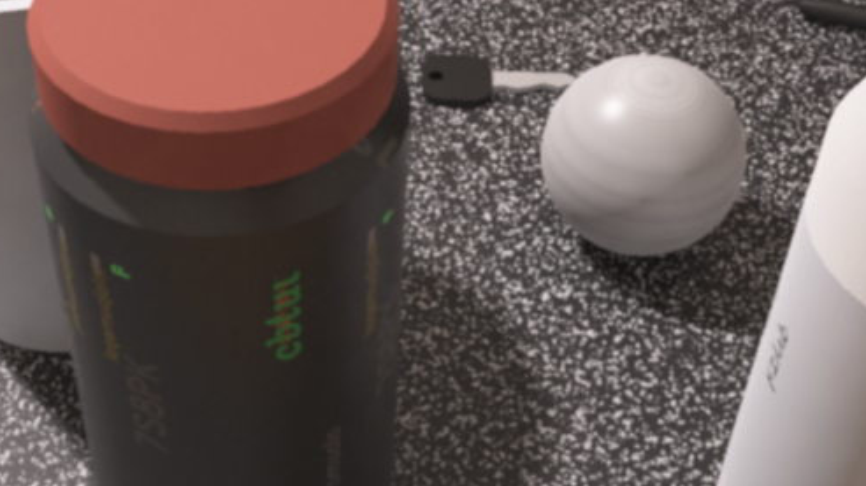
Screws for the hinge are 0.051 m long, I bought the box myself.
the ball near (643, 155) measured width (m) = 0.045
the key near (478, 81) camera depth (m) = 0.402
